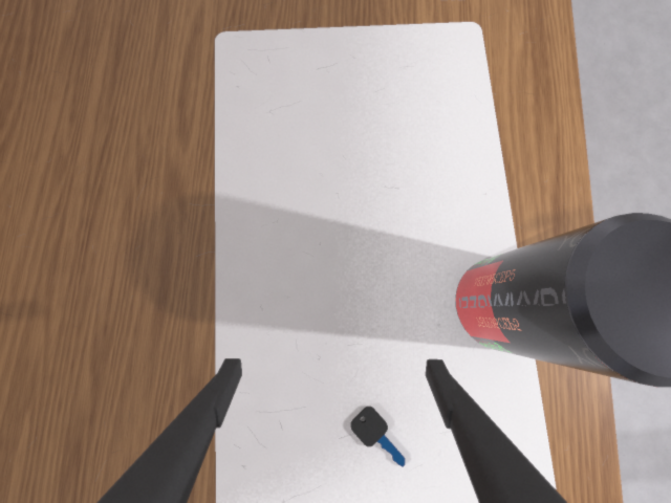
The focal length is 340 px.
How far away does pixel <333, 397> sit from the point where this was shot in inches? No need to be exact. 9
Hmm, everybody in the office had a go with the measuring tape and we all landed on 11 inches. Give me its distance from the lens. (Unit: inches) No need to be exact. 11
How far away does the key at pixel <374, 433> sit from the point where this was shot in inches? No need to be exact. 11
